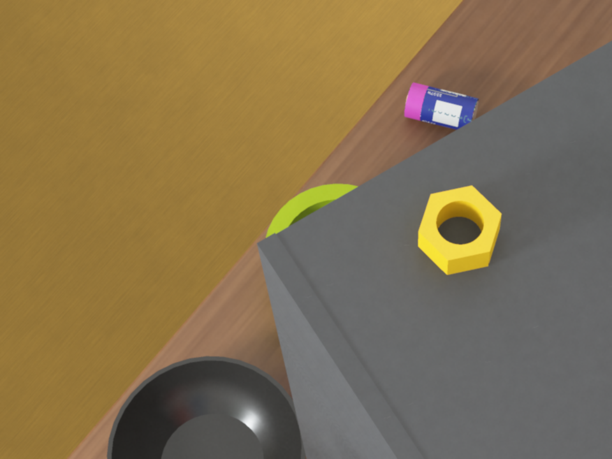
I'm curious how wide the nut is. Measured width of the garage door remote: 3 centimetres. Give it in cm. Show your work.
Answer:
Distance ≈ 68.8 cm
Edge pixels: (423, 218), (495, 241)
Apparent size = √((495 - 423)² + (241 - 218)²) = 76 px
Focal length ≈ 1590 px
Actual size = distance × apparent size / focal length = 68.8 × 76 / 1590 = 3.3 cm
